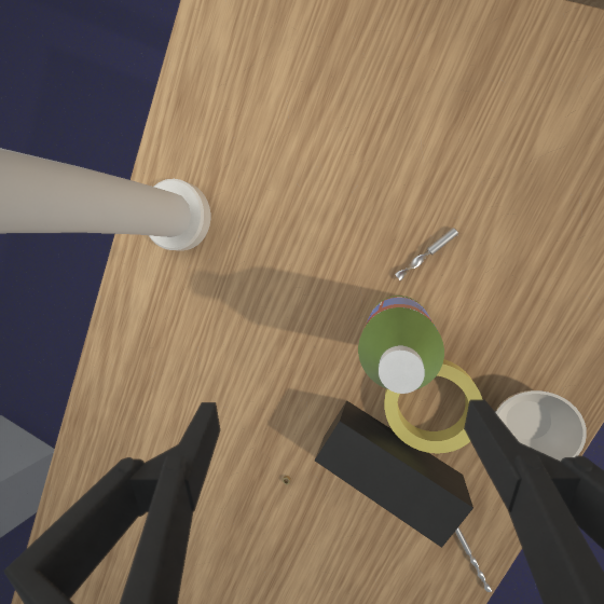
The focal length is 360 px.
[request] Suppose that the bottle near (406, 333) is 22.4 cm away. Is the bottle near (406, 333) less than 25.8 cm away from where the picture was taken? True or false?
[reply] True.
